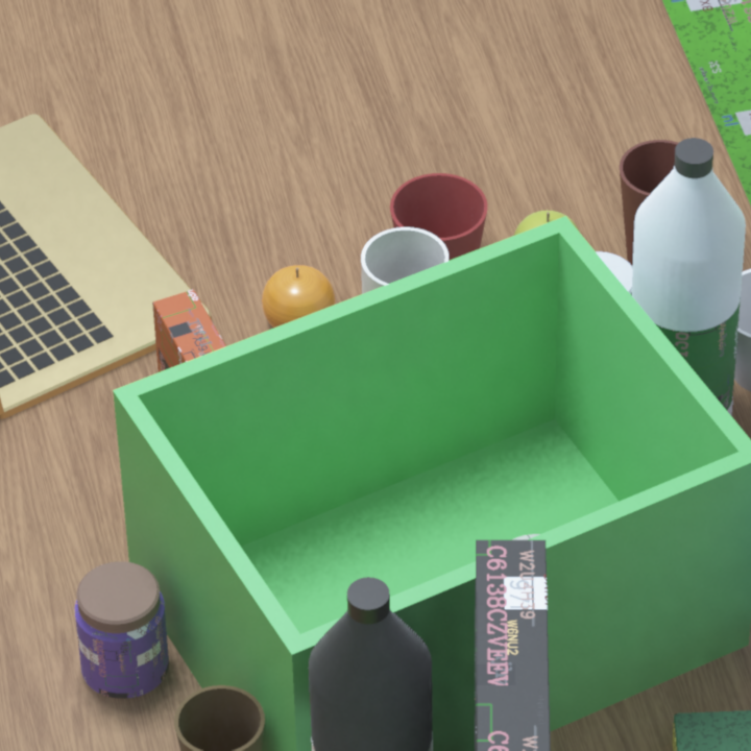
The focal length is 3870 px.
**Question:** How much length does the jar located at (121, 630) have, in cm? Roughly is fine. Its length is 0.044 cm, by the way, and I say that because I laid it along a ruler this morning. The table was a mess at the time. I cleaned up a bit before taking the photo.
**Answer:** I think there's been a mix-up: it looks like 11 cm, not 0.044 cm.

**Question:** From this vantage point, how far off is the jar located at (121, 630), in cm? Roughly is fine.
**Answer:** I'd estimate 297 cm.

